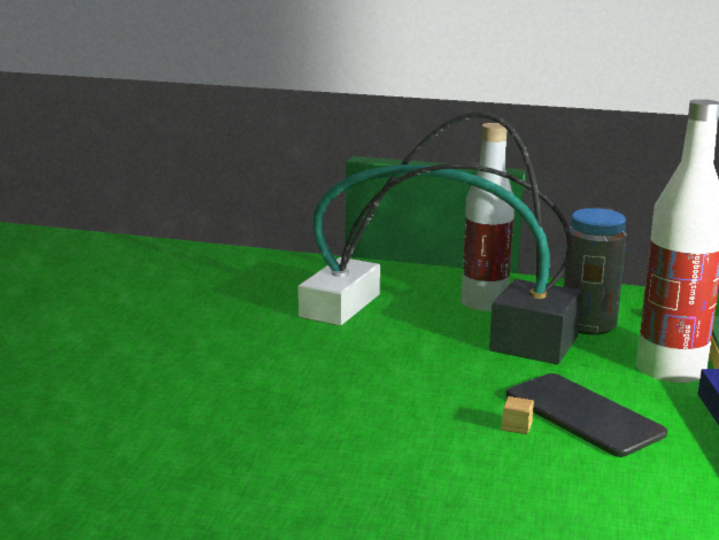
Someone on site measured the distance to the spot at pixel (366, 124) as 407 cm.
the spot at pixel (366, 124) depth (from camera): 407 cm
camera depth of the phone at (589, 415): 84.7 cm
